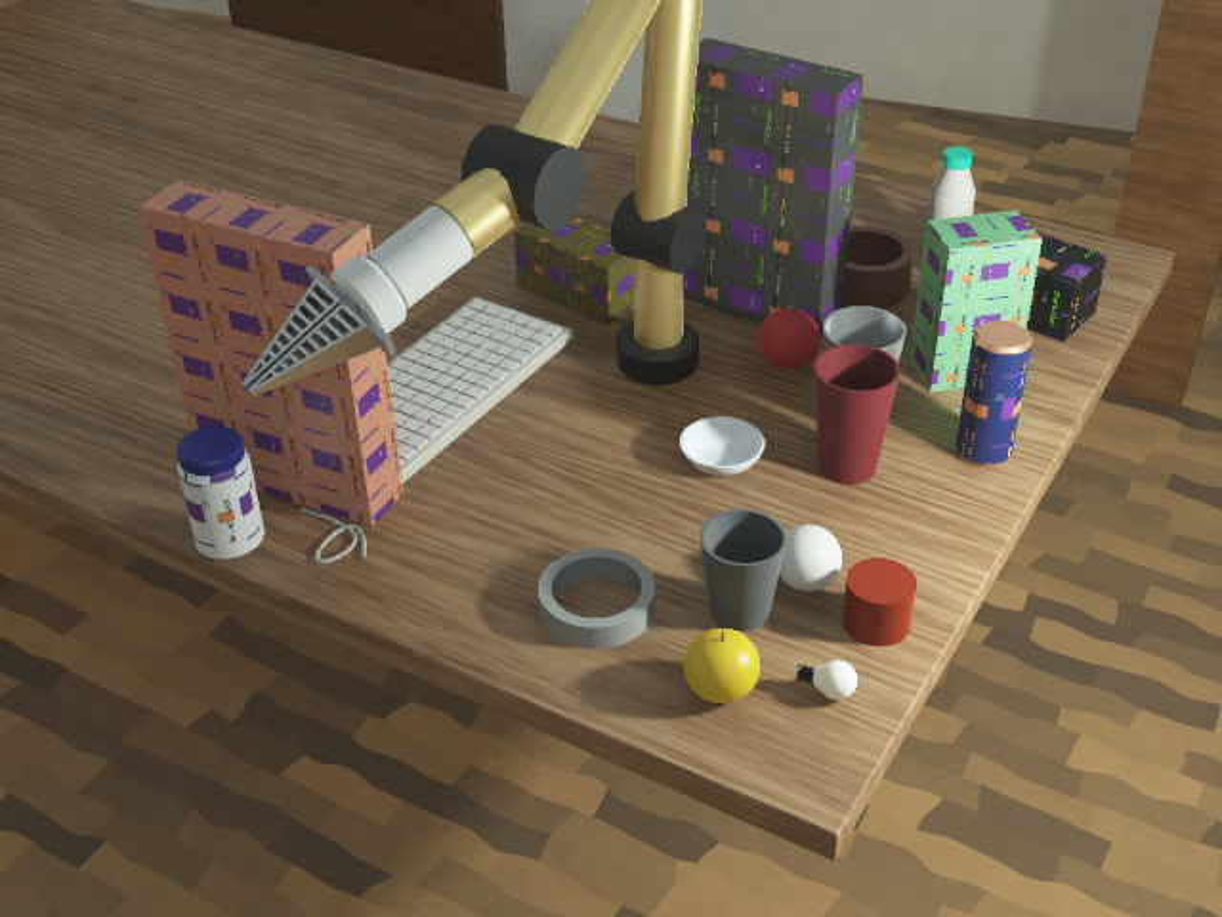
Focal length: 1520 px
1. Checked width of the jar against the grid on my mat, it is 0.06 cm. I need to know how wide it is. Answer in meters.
Roughly 0.06 m. The 0.06 cm figure must have the wrong number or unit.
